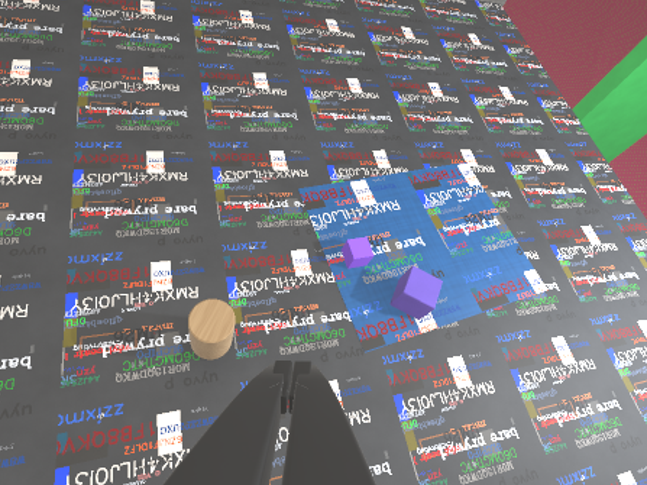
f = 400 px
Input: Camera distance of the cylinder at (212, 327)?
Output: ~35.9 cm
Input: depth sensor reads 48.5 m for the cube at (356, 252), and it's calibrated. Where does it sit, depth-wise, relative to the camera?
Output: That 48.5 m doesn't fit this picture. I'd estimate 48.5 cm.
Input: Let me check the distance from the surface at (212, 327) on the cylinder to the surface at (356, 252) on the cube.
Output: ~20.2 cm
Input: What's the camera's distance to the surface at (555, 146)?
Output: ~74.7 cm
